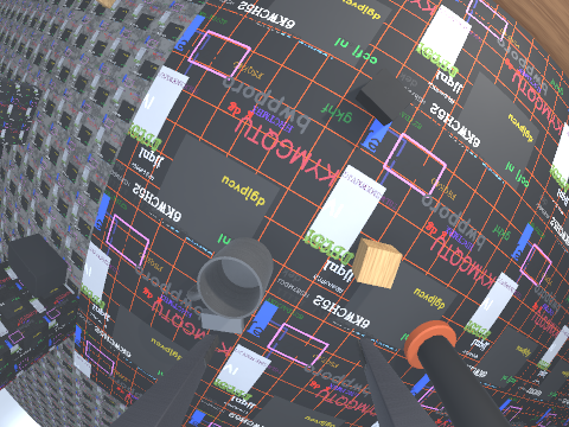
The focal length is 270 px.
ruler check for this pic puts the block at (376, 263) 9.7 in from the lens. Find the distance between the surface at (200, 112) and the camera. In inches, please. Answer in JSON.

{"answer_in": 10.9}

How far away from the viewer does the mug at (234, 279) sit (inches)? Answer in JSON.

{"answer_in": 11.7}

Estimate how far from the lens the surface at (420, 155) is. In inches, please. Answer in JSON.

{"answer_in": 10.3}

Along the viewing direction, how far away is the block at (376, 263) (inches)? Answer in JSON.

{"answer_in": 9.7}

